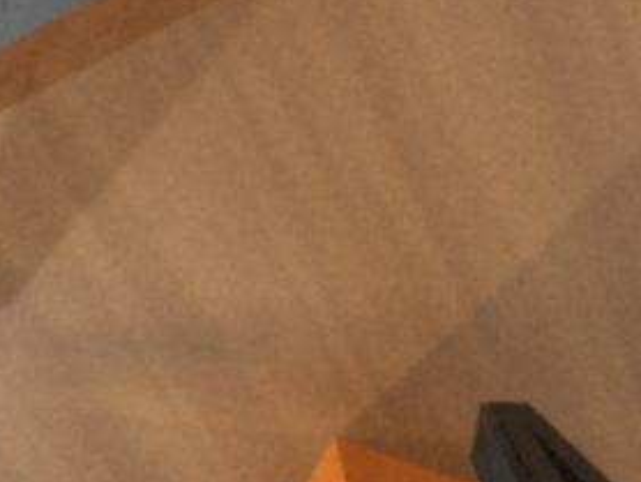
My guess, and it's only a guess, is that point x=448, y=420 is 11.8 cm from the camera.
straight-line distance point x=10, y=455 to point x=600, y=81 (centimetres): 8.1
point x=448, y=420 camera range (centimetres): 10.7
